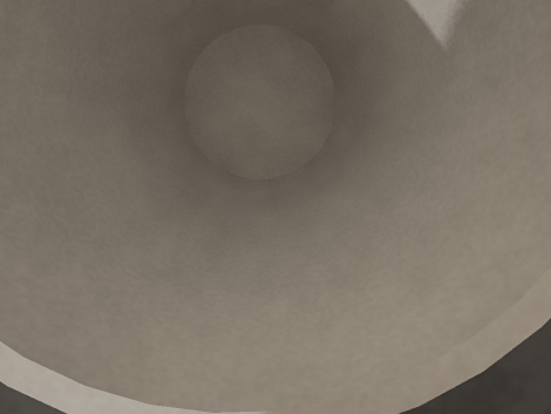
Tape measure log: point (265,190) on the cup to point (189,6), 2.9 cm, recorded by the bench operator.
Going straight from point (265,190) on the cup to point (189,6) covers 2.9 cm.
